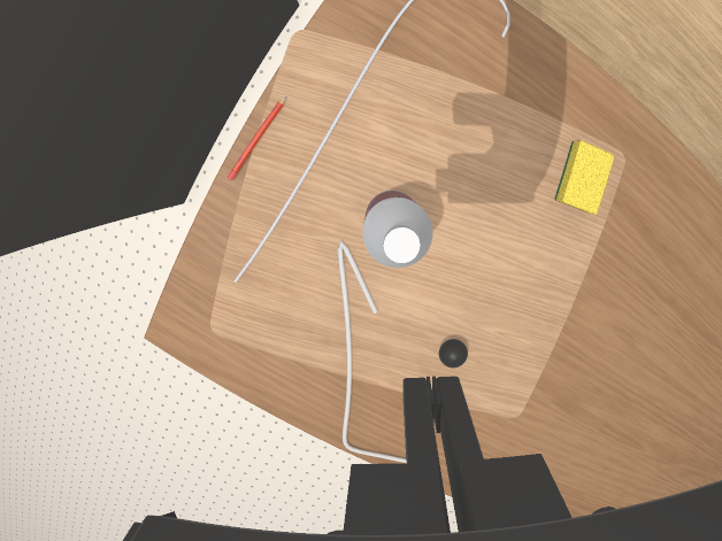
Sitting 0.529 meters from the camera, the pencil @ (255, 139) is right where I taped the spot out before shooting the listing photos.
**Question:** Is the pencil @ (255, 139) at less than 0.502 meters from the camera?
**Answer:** no

